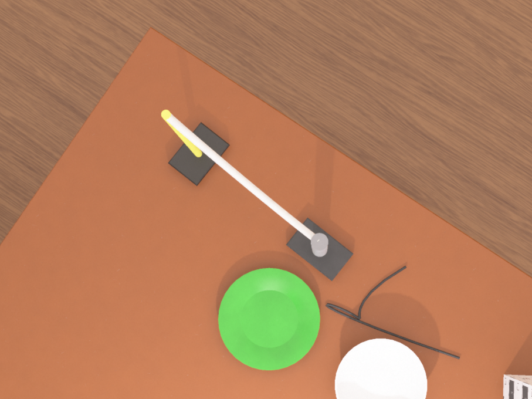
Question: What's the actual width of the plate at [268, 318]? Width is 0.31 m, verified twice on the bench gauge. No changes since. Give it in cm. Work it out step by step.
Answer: True size = 31.0 cm (given)
Answer: 31.0 cm
